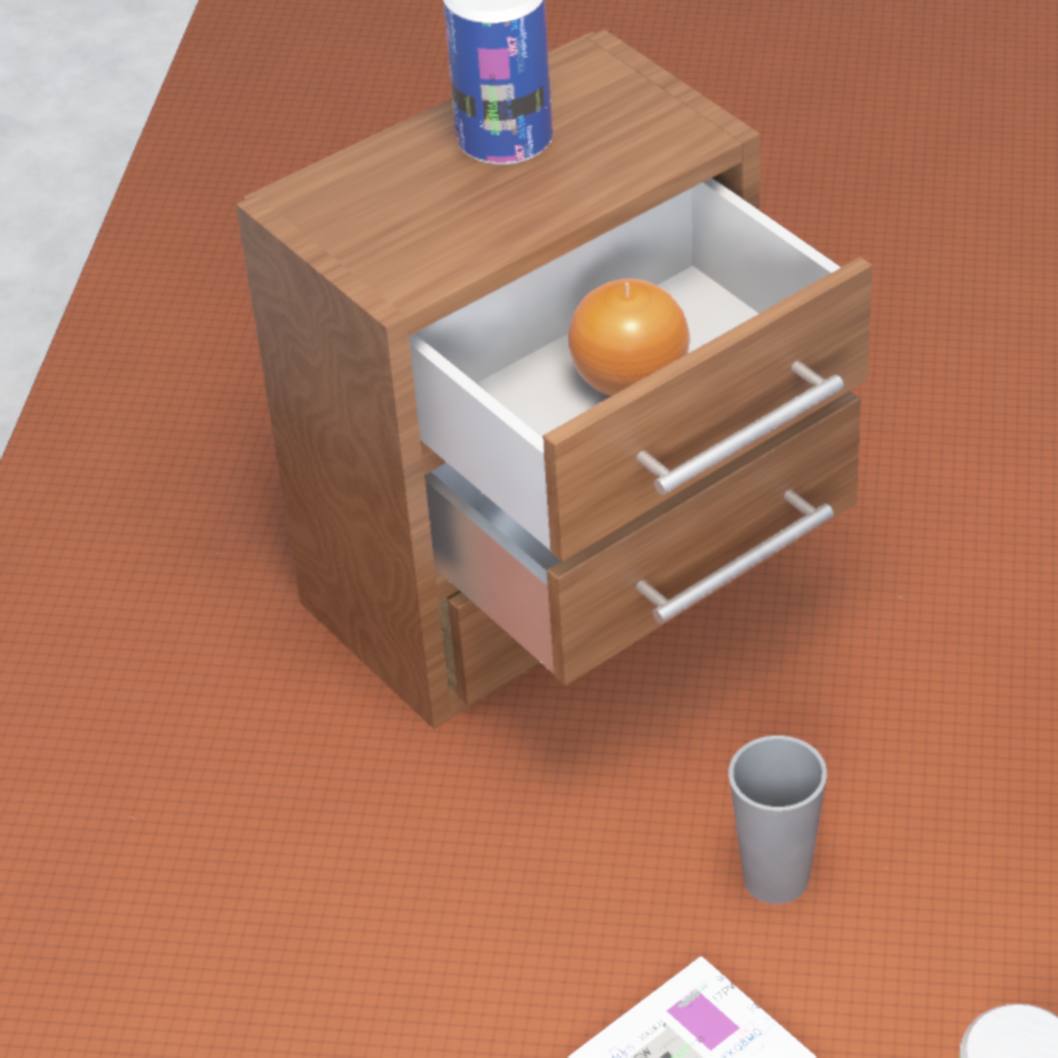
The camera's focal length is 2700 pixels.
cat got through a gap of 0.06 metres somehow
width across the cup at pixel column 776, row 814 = 0.06 metres.
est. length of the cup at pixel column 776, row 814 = 0.12 metres.
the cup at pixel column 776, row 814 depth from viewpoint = 1.77 metres.
